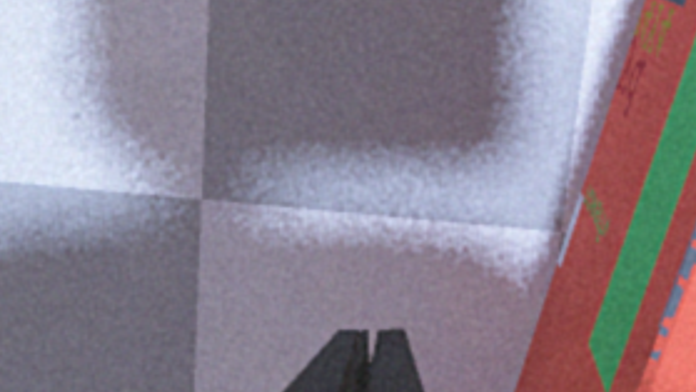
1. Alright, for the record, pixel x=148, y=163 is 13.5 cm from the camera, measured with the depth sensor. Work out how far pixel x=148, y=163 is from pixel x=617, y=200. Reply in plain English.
Straight line: 6 cm.
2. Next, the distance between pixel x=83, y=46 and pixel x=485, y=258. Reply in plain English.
I get 5.6 cm.
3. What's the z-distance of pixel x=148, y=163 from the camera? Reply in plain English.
It's 13.5 cm.
